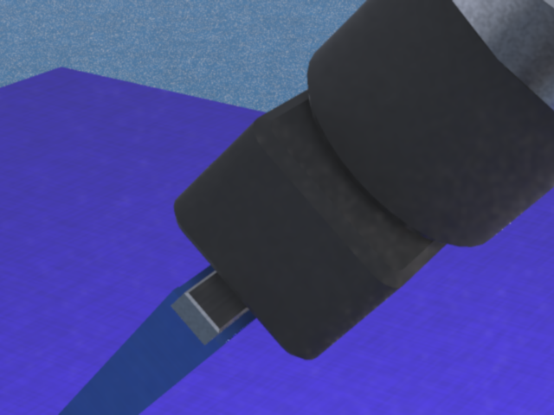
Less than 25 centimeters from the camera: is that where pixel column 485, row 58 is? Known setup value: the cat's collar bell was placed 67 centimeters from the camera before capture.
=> Nope
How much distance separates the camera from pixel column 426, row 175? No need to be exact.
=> 33 centimeters
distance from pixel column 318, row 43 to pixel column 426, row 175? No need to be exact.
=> 468 centimeters
